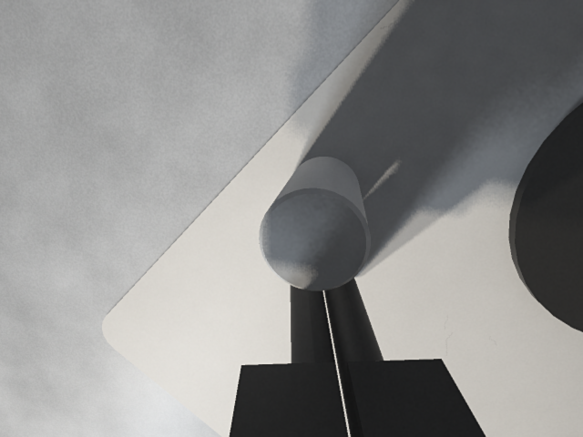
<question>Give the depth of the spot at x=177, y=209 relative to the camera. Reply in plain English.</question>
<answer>The z-distance from the camera to the spot at x=177, y=209 is 0.12 metres.</answer>
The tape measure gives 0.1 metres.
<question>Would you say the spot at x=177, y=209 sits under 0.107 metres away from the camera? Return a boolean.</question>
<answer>true</answer>
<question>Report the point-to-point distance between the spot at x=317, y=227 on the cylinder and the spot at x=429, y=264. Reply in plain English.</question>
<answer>Measured point to point, the spot at x=317, y=227 on the cylinder and the spot at x=429, y=264 are 0.053 metres apart.</answer>
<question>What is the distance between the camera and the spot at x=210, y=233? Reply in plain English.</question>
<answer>The scene depth at the spot at x=210, y=233 is 0.1 metres.</answer>
